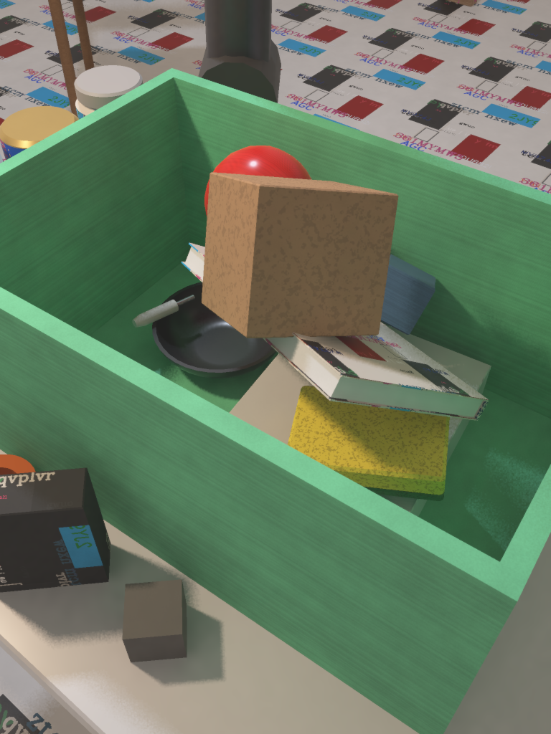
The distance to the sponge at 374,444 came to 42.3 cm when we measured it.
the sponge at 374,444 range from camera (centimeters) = 42.3
